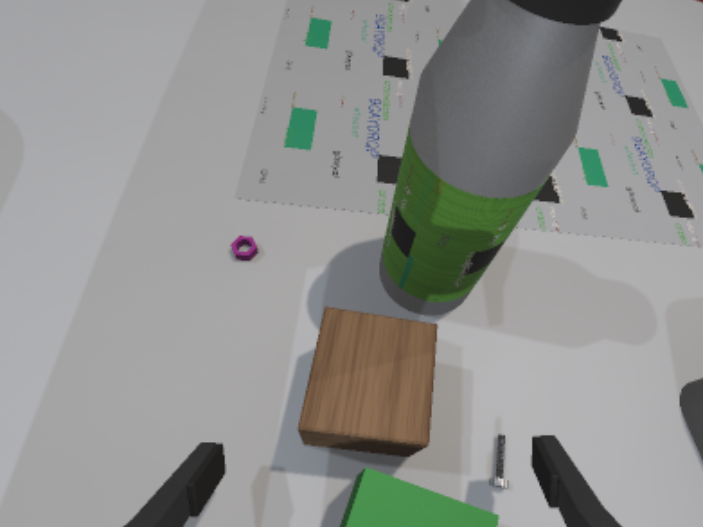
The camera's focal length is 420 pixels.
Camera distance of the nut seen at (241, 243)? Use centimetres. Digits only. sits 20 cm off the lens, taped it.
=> 20
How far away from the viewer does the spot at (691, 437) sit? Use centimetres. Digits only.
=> 16.4
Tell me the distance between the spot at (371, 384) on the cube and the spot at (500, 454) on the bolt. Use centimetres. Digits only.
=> 6.6
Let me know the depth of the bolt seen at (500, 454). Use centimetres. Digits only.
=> 15.6
